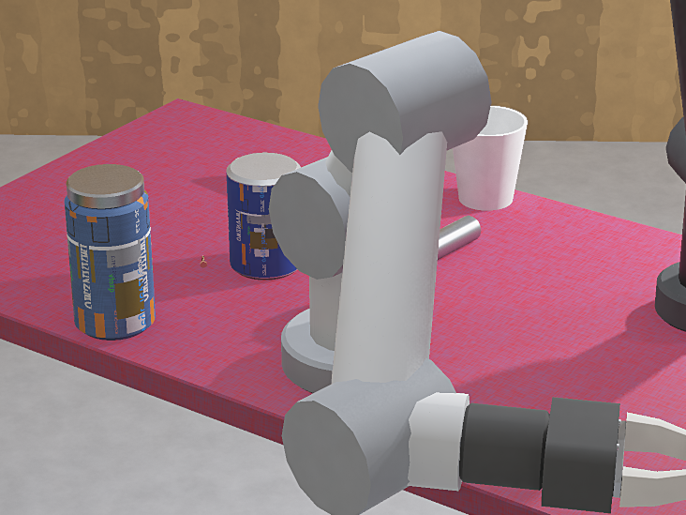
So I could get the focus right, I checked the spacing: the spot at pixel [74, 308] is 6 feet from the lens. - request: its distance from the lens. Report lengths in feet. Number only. 6
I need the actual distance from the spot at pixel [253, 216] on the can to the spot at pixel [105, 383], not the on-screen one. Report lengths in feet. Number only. 5
